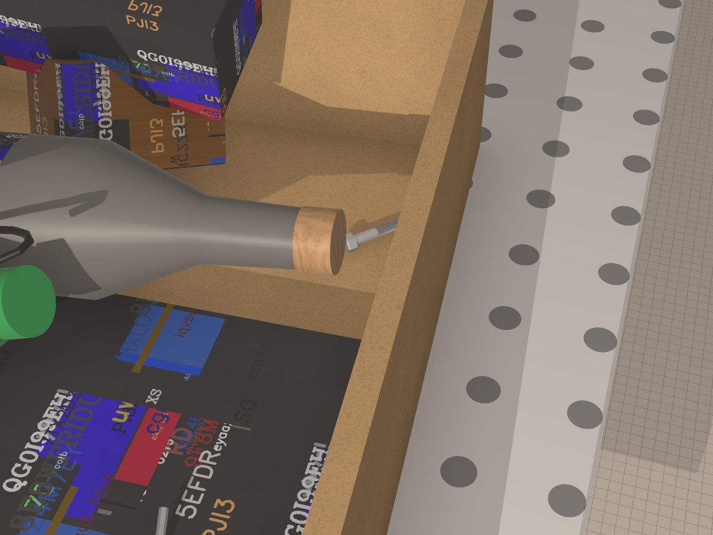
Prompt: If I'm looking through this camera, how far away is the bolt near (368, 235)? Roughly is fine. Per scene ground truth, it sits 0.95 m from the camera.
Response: 0.95 m.

